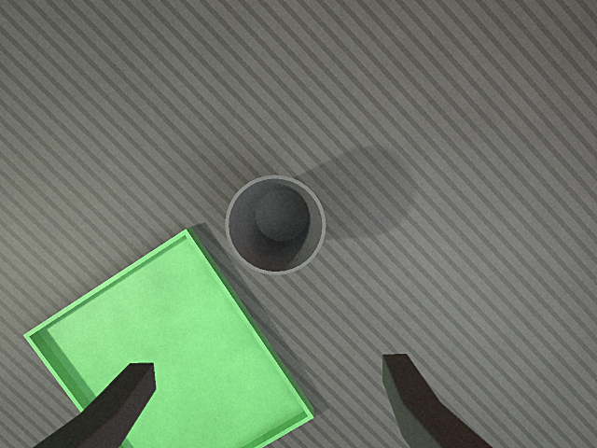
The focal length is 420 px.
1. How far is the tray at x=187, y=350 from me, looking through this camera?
17.7 inches
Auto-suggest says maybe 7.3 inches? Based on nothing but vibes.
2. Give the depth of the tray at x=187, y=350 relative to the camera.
17.7 inches
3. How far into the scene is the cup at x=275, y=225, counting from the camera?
16.9 inches
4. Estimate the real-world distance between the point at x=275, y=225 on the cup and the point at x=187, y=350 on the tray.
6.6 inches
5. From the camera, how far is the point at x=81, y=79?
16.5 inches
